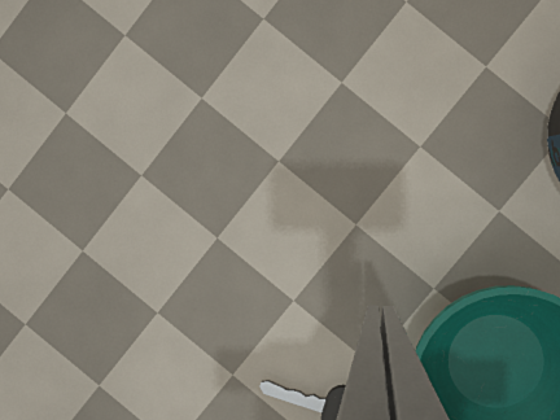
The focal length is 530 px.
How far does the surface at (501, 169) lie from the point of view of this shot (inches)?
9.5 in

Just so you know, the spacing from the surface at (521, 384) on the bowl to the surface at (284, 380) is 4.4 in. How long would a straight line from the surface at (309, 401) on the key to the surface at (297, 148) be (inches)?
4.7 in

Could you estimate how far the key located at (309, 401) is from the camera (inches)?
10.1 in

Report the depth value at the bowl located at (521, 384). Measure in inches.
9.3 in

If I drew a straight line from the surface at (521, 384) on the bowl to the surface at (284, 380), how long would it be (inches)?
4.4 in

